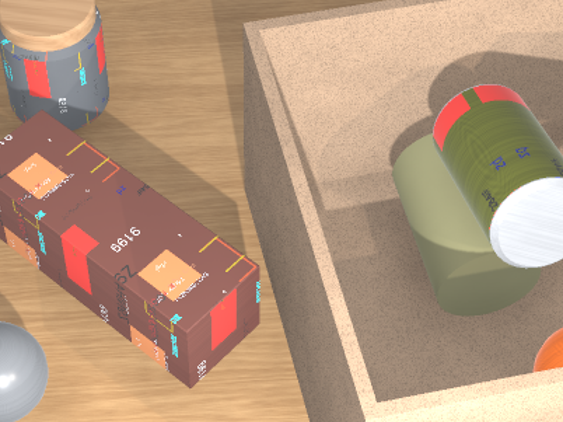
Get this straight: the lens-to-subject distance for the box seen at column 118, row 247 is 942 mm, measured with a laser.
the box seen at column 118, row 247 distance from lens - 942 mm
